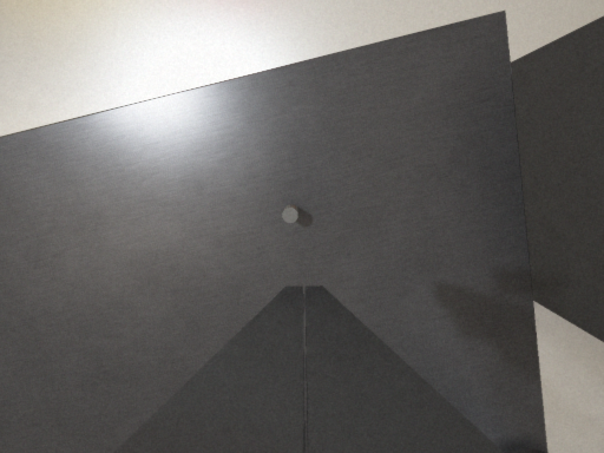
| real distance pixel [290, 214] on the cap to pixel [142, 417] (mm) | 337 |
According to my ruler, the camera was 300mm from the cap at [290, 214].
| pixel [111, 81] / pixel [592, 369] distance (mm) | 1679 |
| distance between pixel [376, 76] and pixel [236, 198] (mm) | 181 |
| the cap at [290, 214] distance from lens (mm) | 300 |
